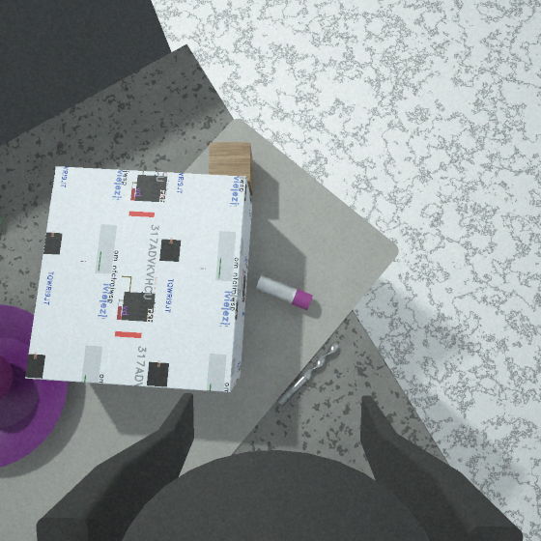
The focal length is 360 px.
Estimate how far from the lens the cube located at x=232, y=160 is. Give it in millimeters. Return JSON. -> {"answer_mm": 441}
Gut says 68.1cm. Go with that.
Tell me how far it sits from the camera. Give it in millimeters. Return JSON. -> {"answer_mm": 441}
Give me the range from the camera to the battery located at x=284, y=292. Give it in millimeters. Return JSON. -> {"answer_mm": 448}
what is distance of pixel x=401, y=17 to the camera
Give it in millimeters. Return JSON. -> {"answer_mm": 1521}
